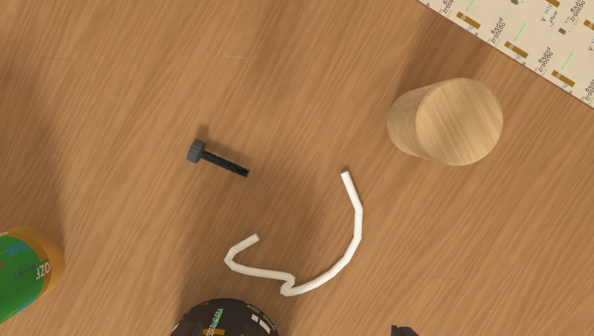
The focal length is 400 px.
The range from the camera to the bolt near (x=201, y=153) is 9 in.
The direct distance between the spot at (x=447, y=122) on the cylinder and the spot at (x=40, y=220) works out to 10 in.
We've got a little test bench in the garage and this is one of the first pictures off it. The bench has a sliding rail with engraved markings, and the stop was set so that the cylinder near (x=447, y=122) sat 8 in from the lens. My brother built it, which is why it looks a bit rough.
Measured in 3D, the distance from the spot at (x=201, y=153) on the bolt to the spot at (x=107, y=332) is 6 in.
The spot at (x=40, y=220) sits 11 in from the camera.
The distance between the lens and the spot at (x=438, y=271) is 11 in.
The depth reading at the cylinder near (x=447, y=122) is 8 in.
